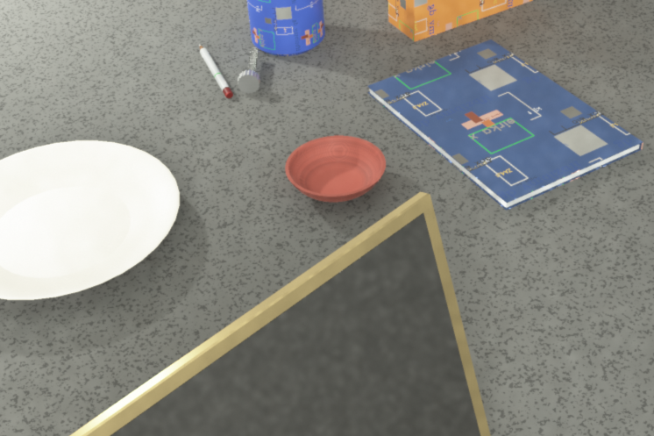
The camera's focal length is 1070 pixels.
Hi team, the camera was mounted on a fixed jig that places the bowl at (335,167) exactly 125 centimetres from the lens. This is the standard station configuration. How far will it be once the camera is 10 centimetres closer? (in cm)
115 centimetres
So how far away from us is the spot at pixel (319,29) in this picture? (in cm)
approx. 145.6 centimetres
